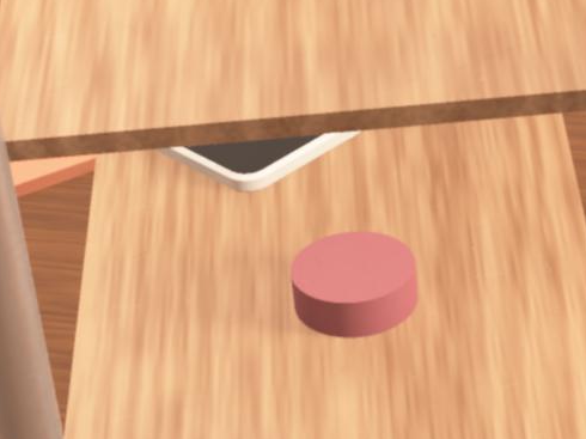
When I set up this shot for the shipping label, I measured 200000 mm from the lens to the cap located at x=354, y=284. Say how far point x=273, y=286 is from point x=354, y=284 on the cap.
About 43 mm
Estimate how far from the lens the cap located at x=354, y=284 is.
200000 mm can't be right. It looks like about 804 mm.
